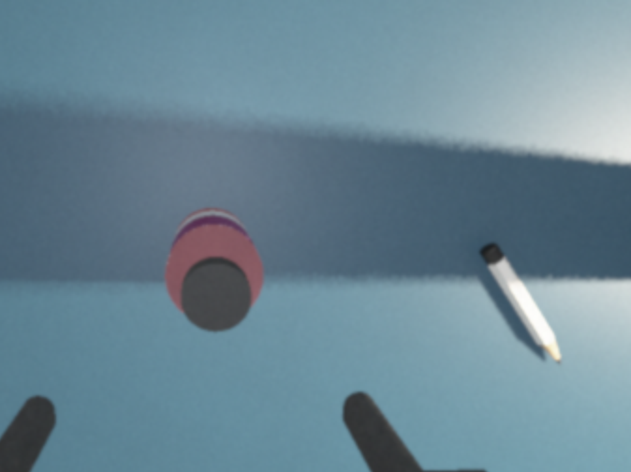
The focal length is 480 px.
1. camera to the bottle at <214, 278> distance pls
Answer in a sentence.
The range from the camera to the bottle at <214, 278> is 19 centimeters.
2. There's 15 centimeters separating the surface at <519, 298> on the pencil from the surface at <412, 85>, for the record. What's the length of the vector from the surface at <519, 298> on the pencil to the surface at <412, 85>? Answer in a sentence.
In the real scene, the surface at <519, 298> on the pencil and the surface at <412, 85> are separated by 15 centimeters, point to point.
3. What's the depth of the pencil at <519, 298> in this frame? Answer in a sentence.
The pencil at <519, 298> has a depth from the camera of 33.8 centimeters.
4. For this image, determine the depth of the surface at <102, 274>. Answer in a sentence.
The range from the camera to the surface at <102, 274> is 28.1 centimeters.
